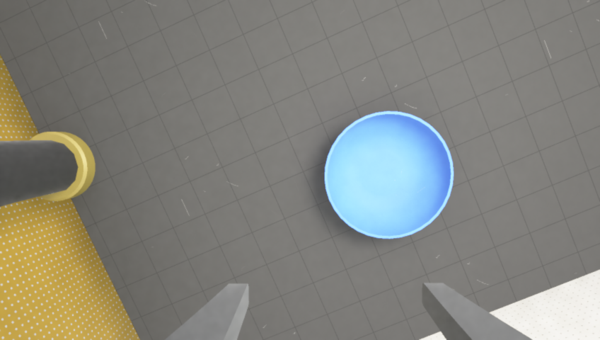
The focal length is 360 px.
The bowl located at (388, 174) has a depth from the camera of 46 centimetres.
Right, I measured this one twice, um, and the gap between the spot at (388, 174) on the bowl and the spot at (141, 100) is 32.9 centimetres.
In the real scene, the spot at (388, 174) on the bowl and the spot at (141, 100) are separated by 32.9 centimetres, point to point.
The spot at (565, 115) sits 44.1 centimetres from the camera.
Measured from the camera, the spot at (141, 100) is 45.7 centimetres away.
